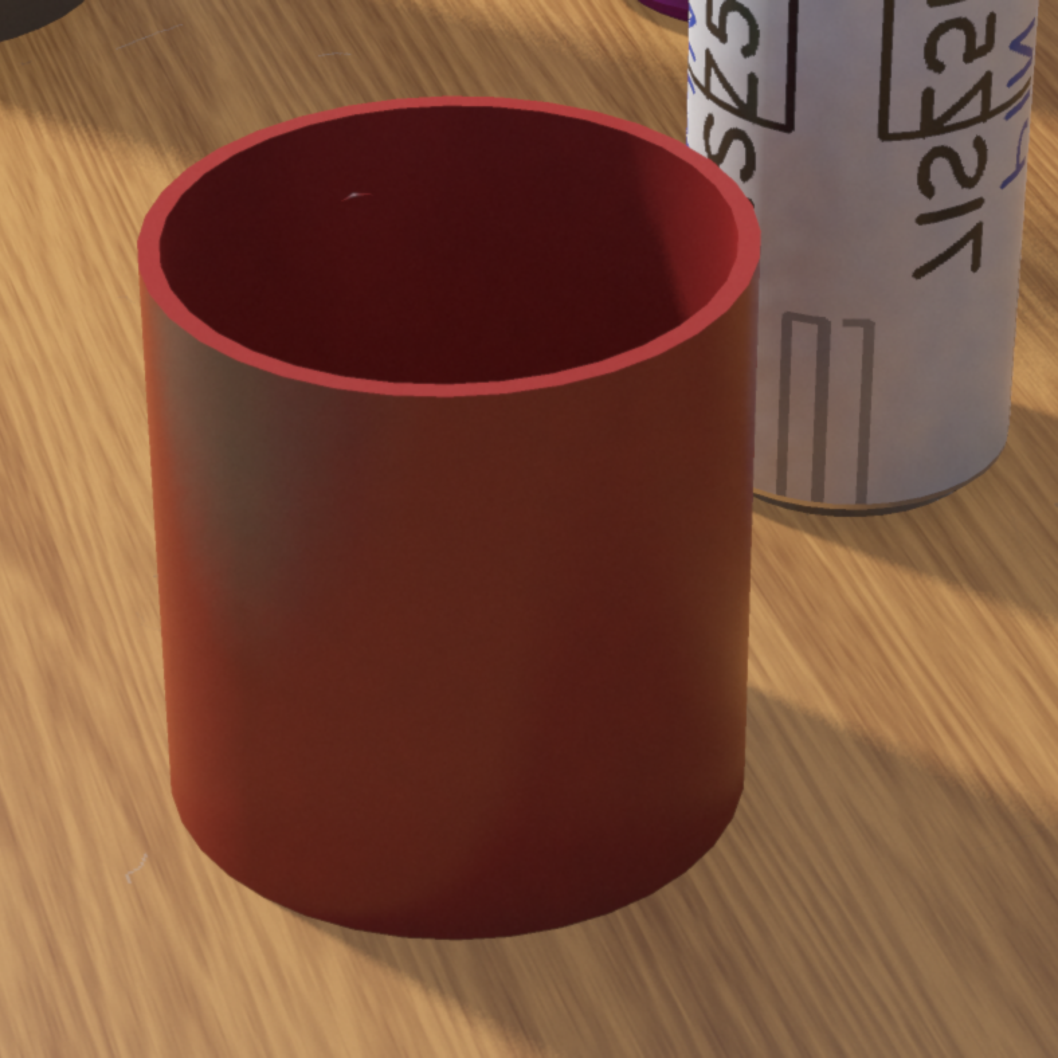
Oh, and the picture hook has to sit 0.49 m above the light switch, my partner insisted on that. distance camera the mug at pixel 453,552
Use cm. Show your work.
True span ≈ 8.2 cm
Opposite edges: (155, 518), (751, 518)
Span in pixels = 751 - 155 = 596 px
Focal length ≈ 4110 px
Depth = focal length × true span / span in pixels = 4110 × 8.2 / 596 = 56.5 cm
